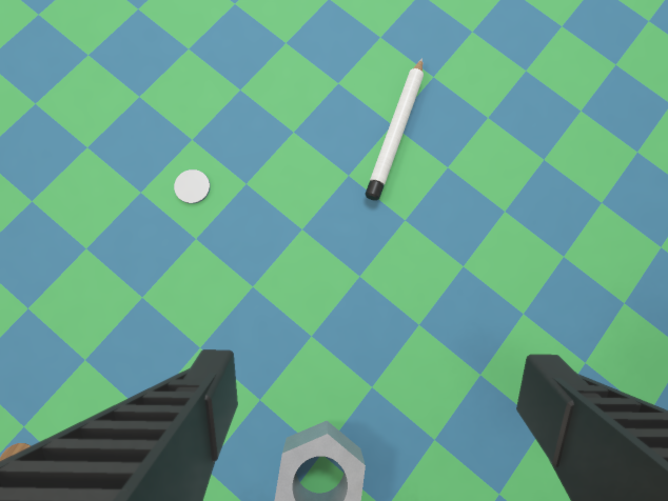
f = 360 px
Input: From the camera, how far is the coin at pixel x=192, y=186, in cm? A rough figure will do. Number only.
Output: 20
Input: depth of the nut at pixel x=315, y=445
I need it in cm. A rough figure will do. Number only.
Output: 16
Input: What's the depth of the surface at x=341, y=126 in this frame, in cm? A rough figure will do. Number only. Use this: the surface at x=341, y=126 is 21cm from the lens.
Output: 21
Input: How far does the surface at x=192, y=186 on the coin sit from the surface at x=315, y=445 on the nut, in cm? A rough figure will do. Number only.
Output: 15
